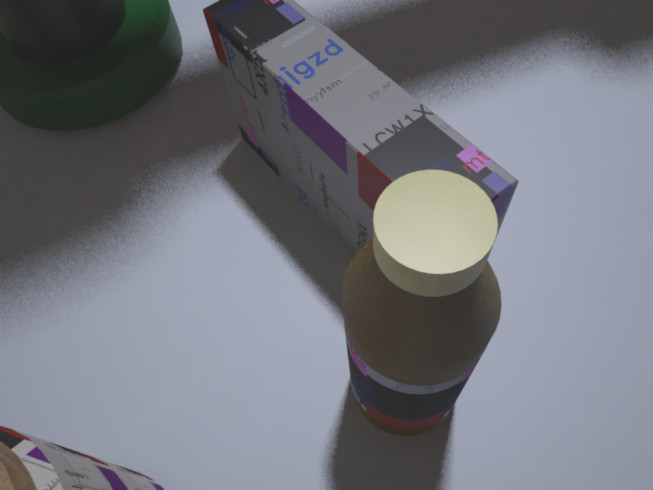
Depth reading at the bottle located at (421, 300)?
Close to 142mm.
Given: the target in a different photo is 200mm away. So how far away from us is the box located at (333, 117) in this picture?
Estimated at 221mm.
